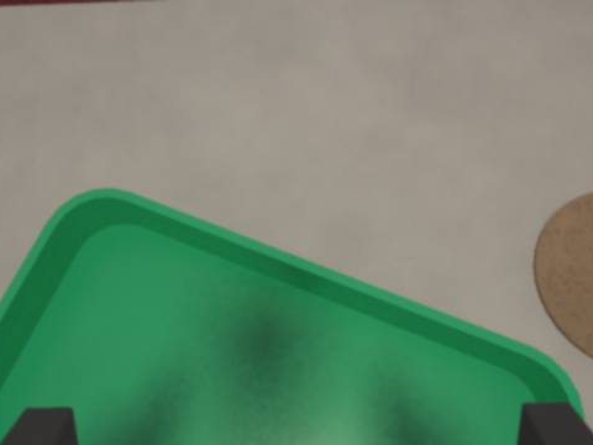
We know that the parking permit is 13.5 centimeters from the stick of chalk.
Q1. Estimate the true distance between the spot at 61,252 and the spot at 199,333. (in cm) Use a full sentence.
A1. Going straight from the spot at 61,252 to the spot at 199,333 covers 8.4 centimeters.

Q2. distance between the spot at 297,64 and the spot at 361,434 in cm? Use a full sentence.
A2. Measured in 3D, the distance from the spot at 297,64 to the spot at 361,434 is 22.3 centimeters.

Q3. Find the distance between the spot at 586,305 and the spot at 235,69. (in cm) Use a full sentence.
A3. In the real scene, the spot at 586,305 and the spot at 235,69 are separated by 24.5 centimeters, point to point.

